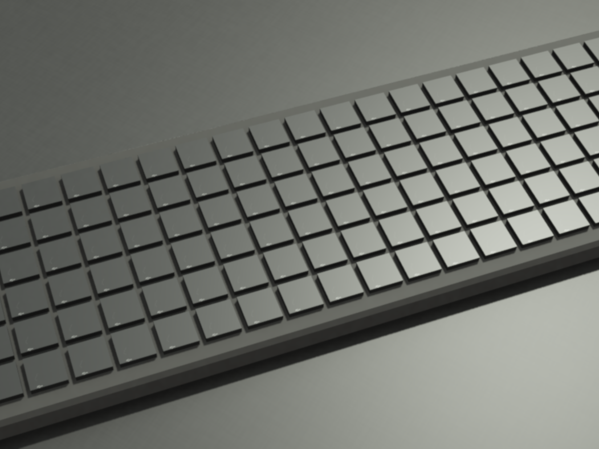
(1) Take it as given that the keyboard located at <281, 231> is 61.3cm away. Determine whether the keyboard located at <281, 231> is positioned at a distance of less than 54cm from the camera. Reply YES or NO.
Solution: NO.
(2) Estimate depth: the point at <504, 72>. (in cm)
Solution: 69.6cm.
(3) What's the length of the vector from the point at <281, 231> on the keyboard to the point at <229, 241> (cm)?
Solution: 3cm.
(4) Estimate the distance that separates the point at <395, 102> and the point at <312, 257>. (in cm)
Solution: 13.1cm.
